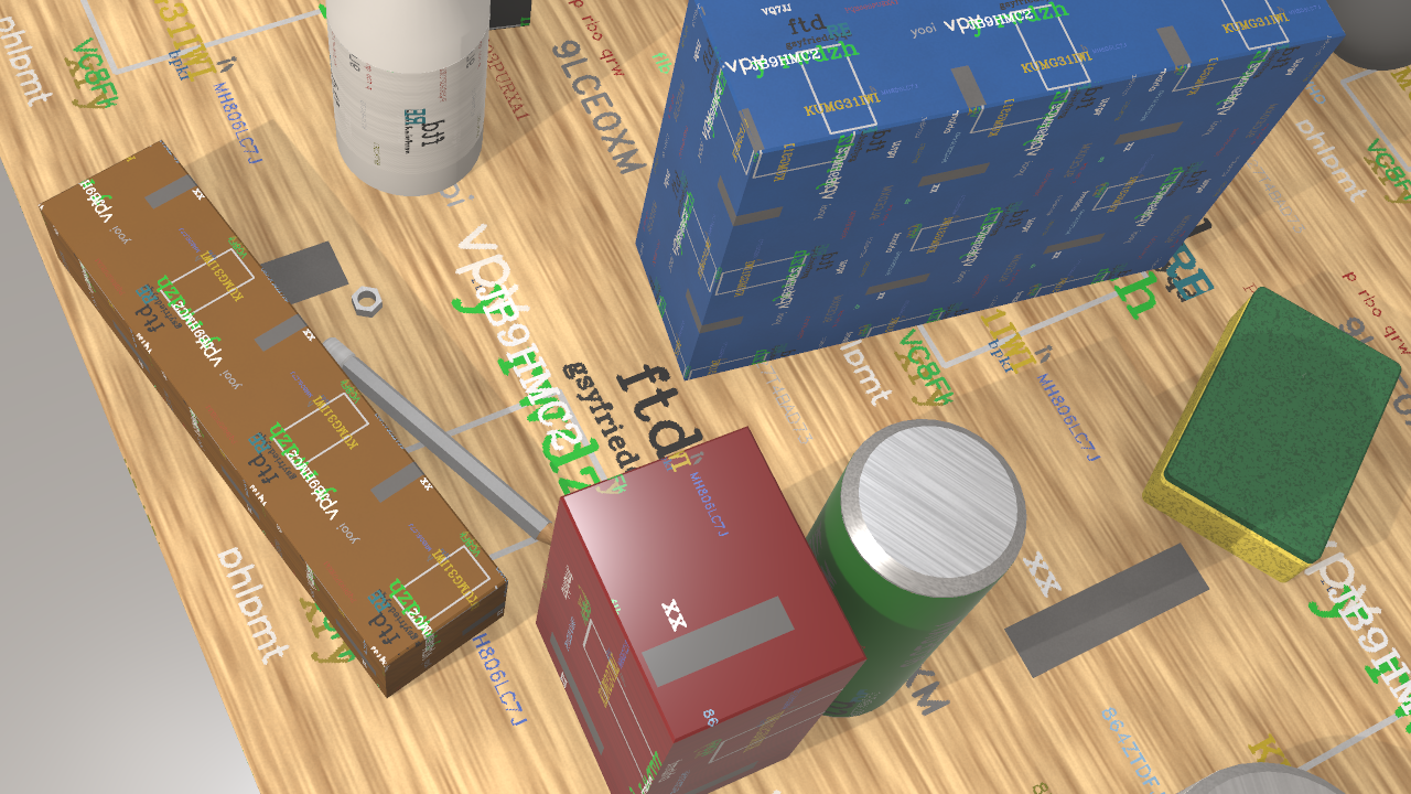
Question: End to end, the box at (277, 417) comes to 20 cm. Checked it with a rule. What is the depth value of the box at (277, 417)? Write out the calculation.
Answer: Physical size = 20.0 cm (given)
Edge pixels: (98, 173), (454, 649)
Size in the image = sqrt((454 - 98)^2 + (649 - 173)^2) = 594 px
Focal length: about 1690 px
Distance from the camera = focal length * physical size / size in the image = 1690 * 20.0 / 594 = 56.9 cm
